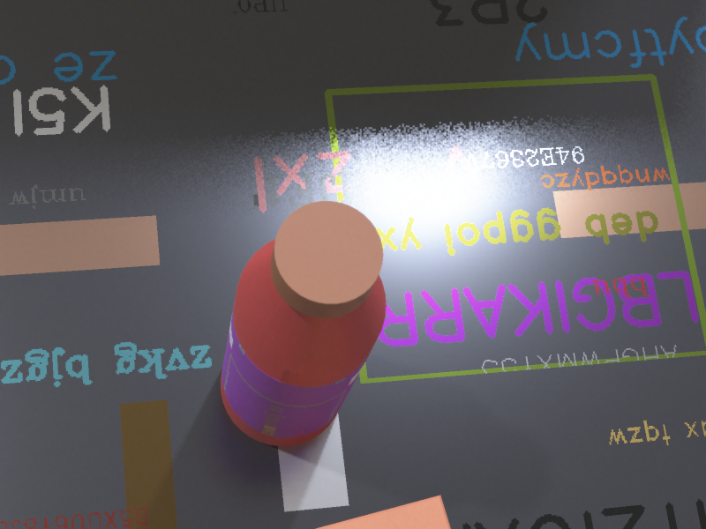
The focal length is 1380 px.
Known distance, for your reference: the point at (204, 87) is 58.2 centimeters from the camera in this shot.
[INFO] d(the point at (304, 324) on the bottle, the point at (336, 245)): 2.9 centimeters
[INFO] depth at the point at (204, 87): 58.2 centimeters
